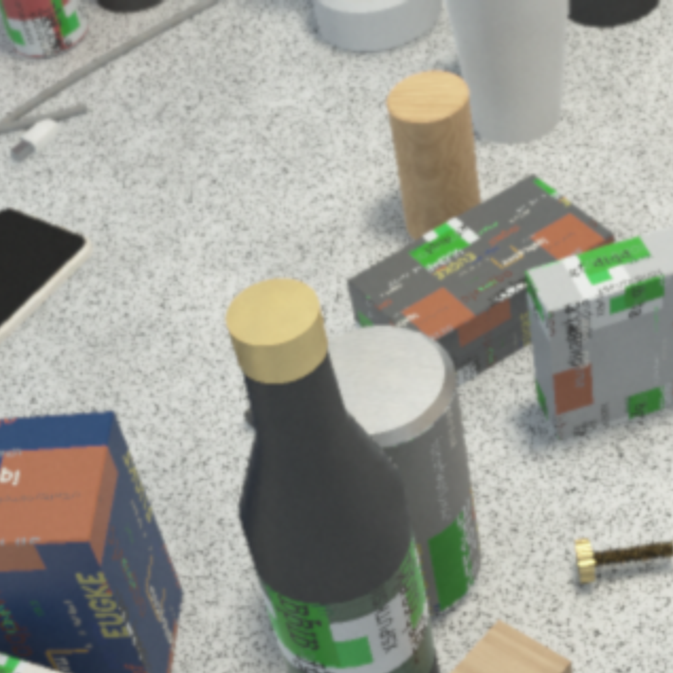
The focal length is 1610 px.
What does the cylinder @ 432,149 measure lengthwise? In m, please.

0.075 metres

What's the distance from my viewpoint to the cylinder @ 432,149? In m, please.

0.799 metres

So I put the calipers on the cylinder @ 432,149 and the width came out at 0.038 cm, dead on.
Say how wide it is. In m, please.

About 0.038 metres, going by the photo. Is 0.038 cm a typo?

